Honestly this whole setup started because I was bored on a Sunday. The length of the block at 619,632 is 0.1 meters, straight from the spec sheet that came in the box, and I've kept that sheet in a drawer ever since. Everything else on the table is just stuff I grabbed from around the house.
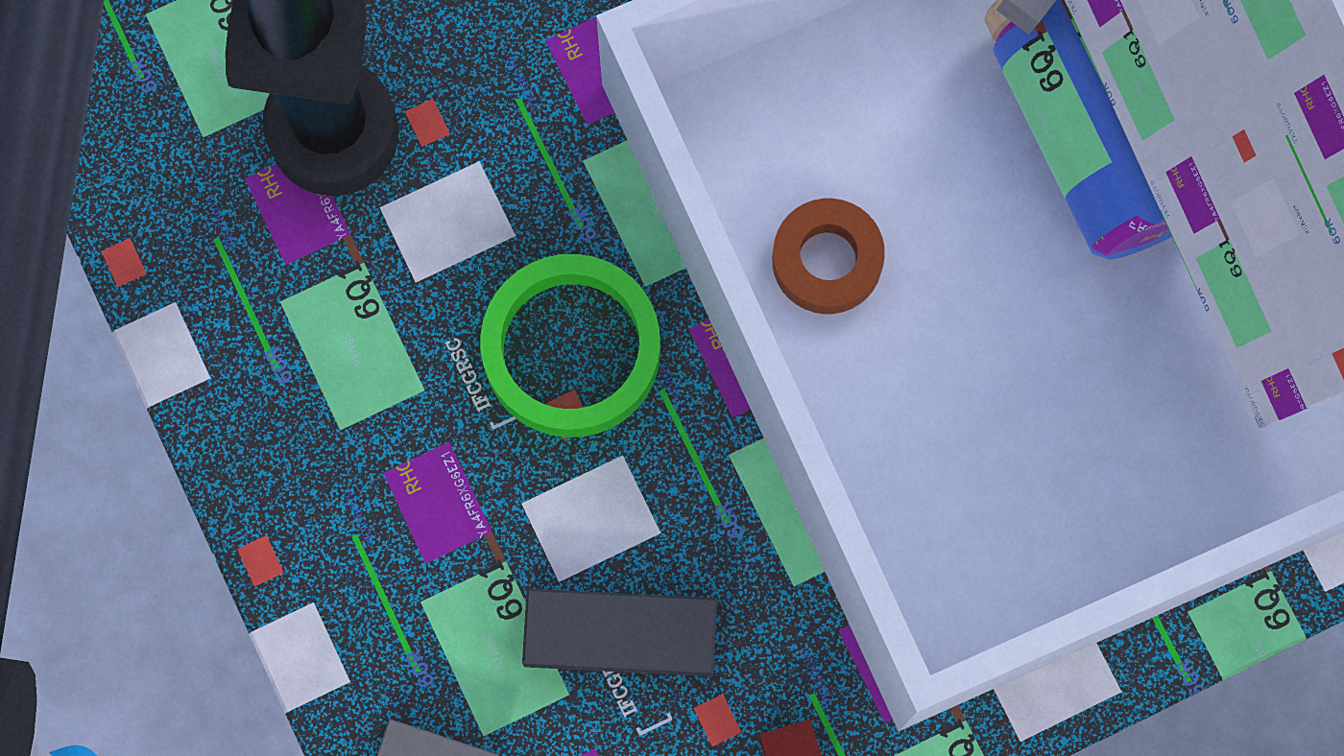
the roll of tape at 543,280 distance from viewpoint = 1.52 meters
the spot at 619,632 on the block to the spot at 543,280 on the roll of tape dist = 0.2 meters
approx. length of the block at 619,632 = 0.1 meters
